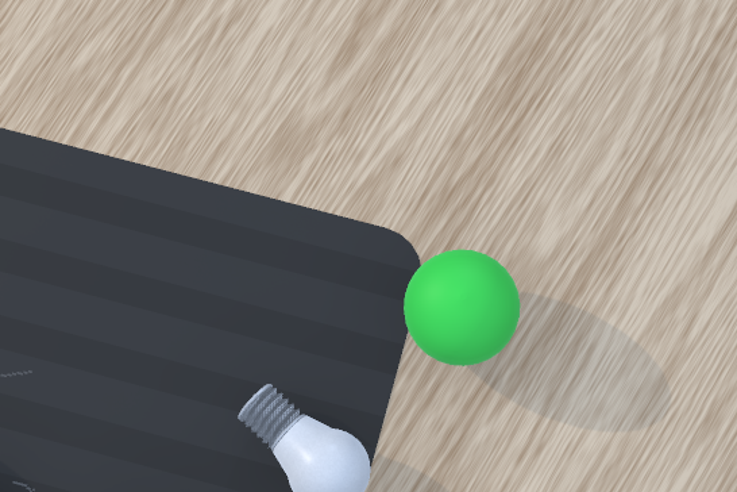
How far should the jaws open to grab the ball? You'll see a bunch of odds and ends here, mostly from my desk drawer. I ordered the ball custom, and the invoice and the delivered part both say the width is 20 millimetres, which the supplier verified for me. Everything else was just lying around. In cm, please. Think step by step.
True span = 2.0 cm (your figure)
No estimate is needed, so the answer is 2.0 cm.
